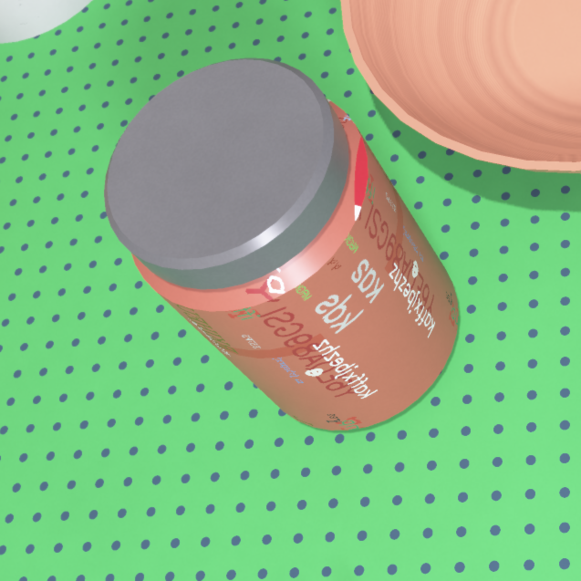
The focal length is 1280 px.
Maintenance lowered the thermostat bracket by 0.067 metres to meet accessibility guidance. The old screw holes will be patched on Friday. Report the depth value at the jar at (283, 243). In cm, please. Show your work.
Actual size ≈ 6.6 cm
Endpoints: (201, 332), (375, 158)
Apparent size = √((375 − 201)² + (332 − 158)²) = 246 px
Distance = focal length × actual size / apparent size = 1280 × 6.6 / 246 = 34.3 cm
